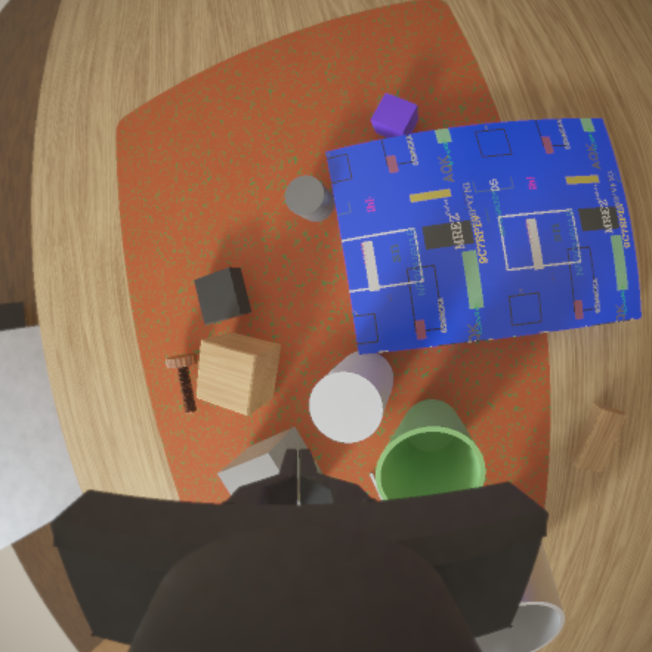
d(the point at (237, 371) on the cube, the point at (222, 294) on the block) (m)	0.07
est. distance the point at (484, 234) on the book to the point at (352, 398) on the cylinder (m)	0.14
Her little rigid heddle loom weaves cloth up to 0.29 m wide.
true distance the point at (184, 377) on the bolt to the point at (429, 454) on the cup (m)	0.22
